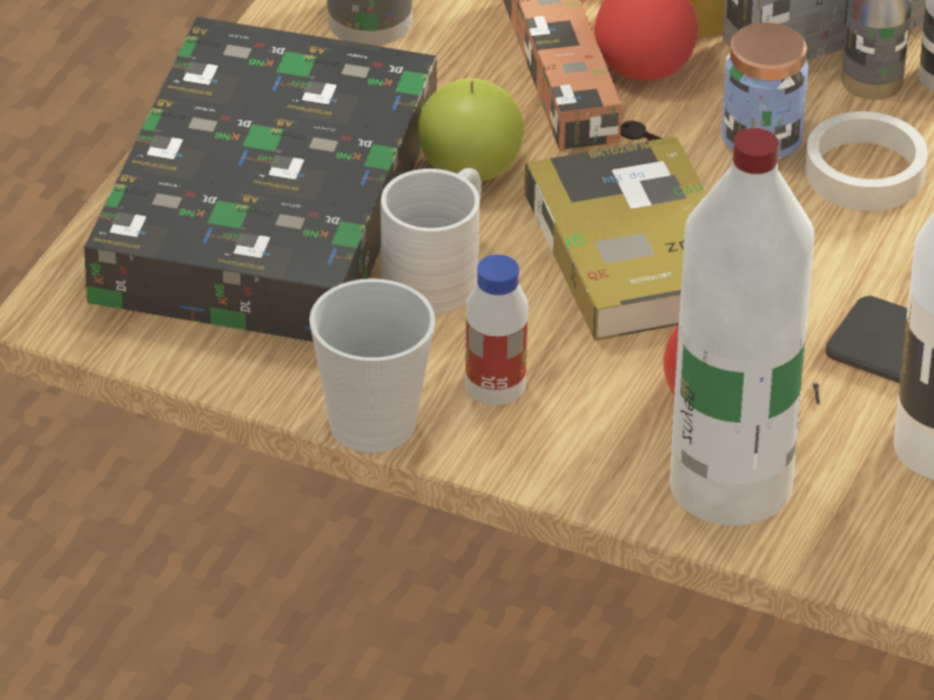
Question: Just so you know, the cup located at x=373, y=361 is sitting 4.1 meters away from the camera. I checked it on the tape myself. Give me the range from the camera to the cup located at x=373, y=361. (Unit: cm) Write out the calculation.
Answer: Distance from the camera = 410.0 cm, as given
So the depth is 410.0 cm.
